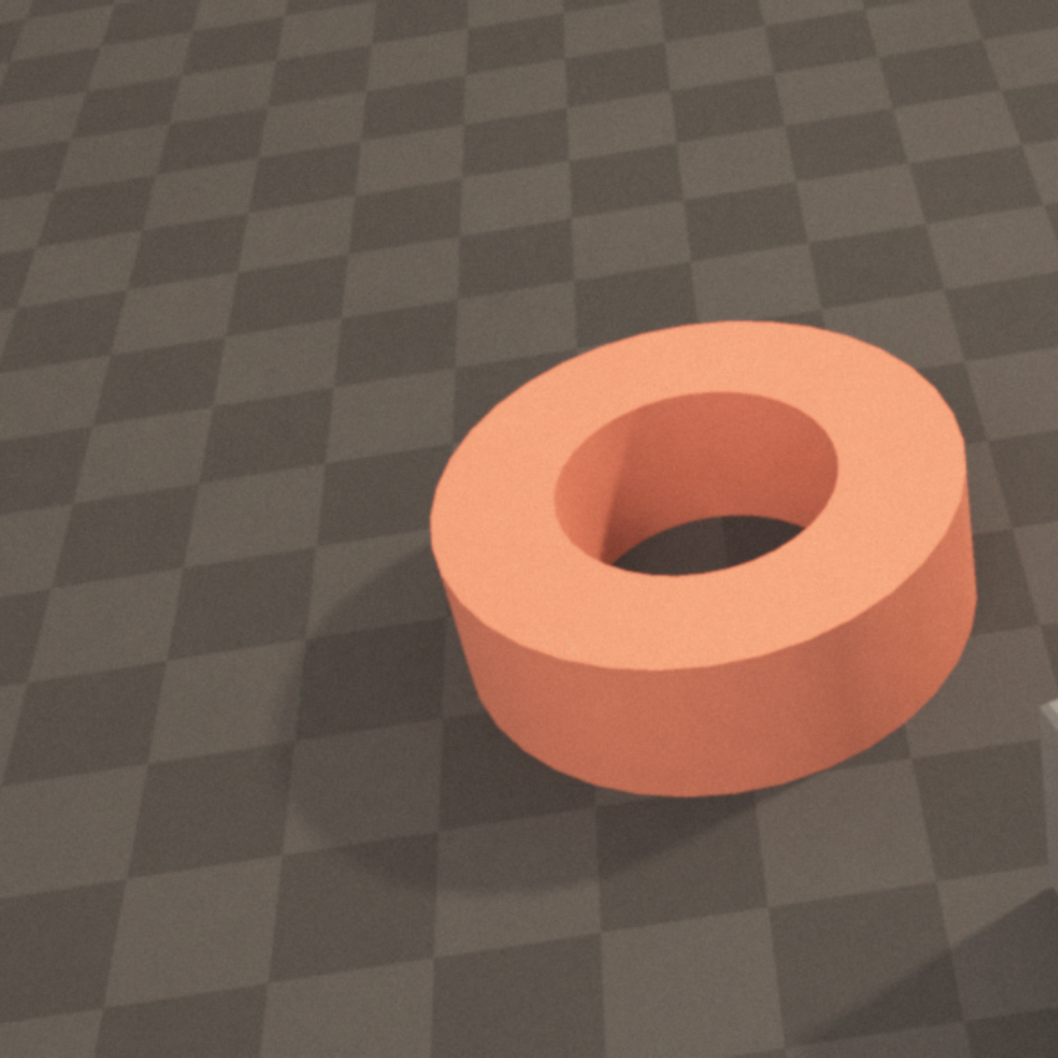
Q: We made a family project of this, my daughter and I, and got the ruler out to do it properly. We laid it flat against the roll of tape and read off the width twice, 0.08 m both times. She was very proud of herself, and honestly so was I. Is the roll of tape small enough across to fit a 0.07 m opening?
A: no
